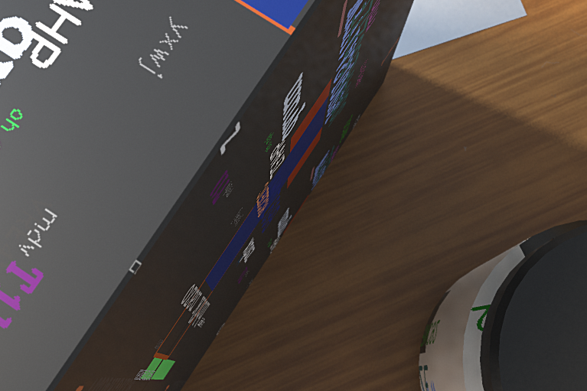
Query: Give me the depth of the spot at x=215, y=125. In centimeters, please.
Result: 14.5
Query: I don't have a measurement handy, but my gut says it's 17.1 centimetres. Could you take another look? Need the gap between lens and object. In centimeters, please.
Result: 14.5
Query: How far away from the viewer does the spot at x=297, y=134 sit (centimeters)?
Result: 22
